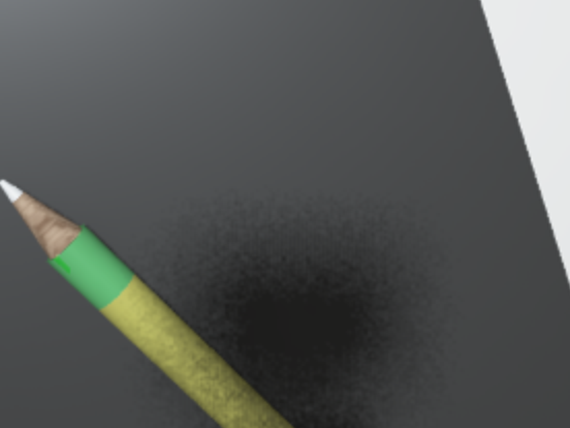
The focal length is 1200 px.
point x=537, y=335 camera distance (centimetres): 27.8
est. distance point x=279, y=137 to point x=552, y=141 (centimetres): 6.3
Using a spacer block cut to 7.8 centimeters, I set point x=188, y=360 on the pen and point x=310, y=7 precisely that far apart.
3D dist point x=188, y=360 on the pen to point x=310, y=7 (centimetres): 7.8
